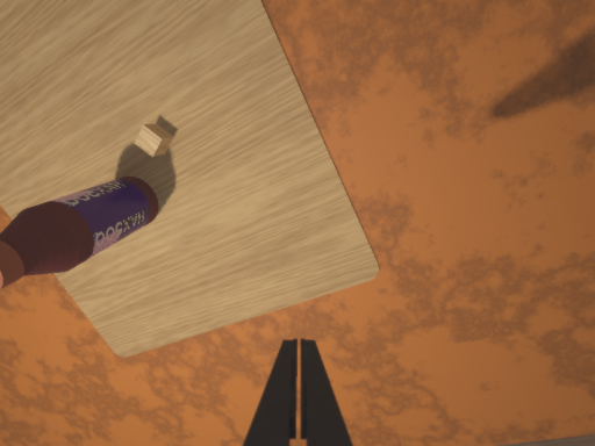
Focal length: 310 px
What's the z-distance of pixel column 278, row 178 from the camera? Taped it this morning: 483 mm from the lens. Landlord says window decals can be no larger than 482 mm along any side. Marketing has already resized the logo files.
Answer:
483 mm
